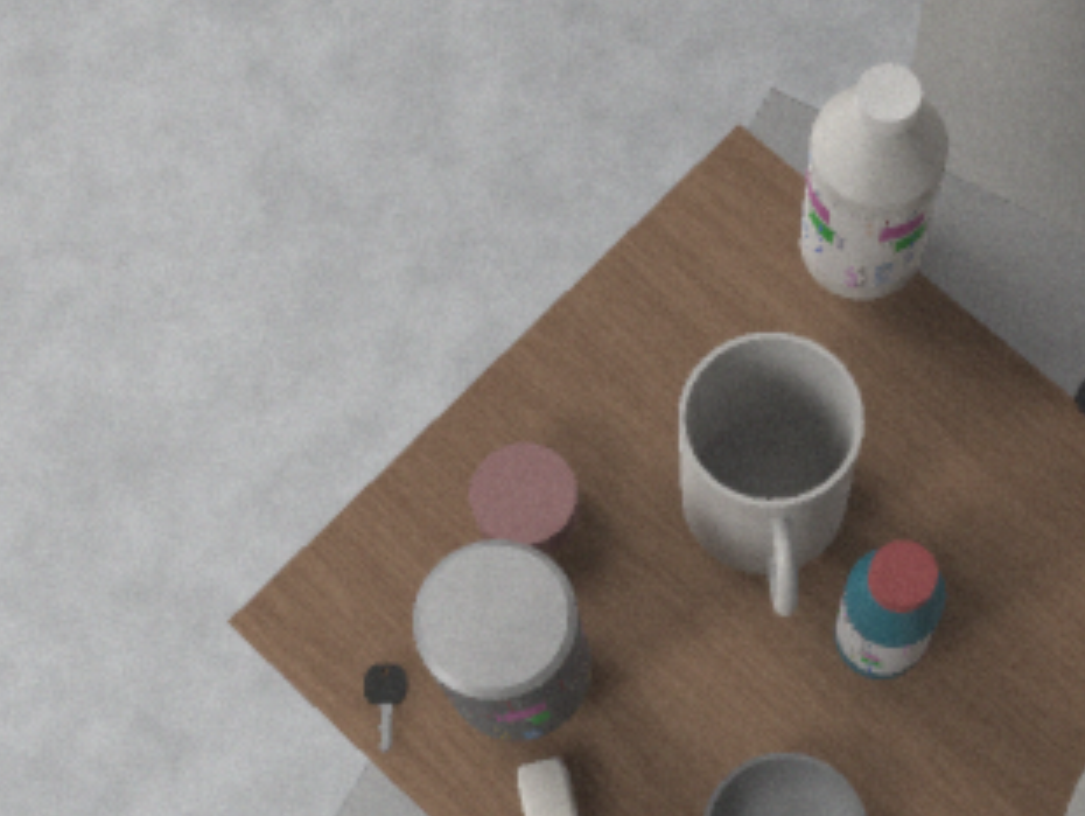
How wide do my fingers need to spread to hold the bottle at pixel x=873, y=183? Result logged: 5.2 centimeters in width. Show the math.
Actual size ≈ 5.2 cm (given)
So the width is 5.2 cm.
